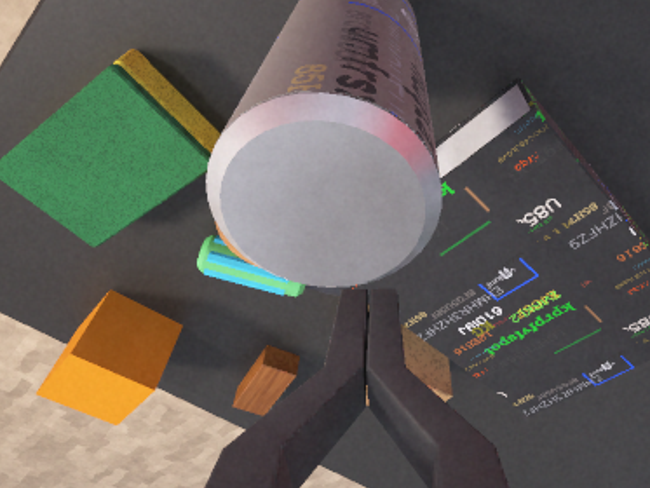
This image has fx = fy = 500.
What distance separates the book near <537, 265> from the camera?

24.4 cm

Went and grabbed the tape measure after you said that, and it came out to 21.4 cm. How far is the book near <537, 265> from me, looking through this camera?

21.4 cm

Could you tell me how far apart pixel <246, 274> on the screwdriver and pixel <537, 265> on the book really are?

13.6 cm

